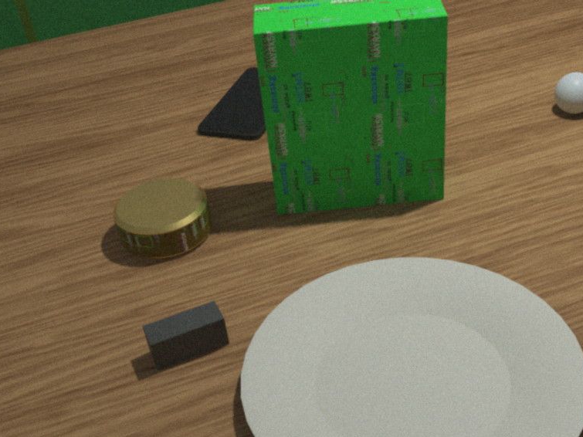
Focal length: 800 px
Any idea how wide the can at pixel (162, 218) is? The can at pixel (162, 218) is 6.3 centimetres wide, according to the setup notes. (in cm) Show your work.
Real size = 6.3 cm (from the question)
Answer: 6.3 cm
